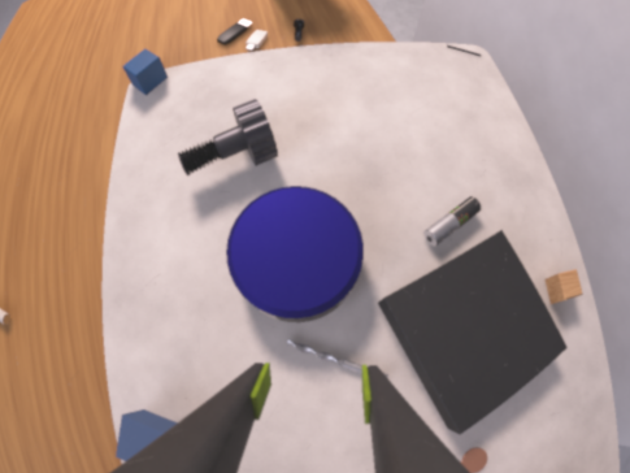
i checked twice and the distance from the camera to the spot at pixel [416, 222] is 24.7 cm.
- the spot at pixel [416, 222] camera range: 24.7 cm
